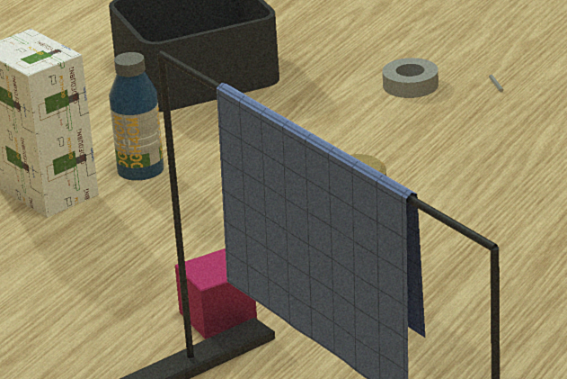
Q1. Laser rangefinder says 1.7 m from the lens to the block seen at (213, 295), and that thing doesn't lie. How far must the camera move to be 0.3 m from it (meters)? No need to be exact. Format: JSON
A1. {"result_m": 1.4}

